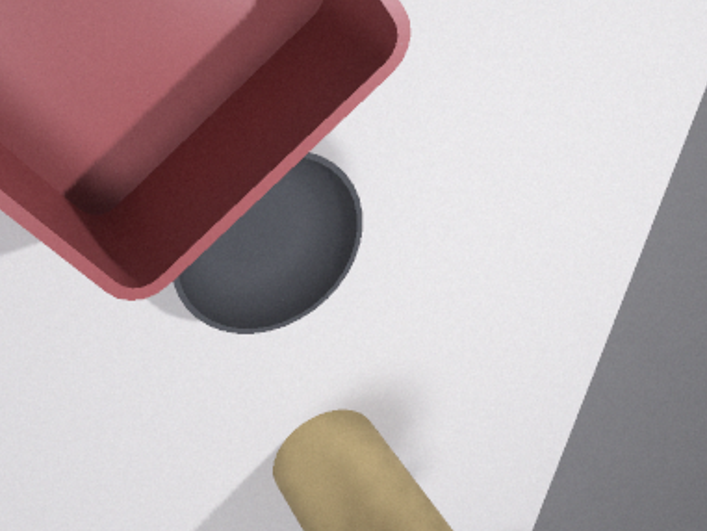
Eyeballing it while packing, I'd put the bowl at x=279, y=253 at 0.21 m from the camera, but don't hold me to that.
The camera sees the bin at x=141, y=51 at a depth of 0.376 m.
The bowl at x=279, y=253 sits 0.458 m from the camera.
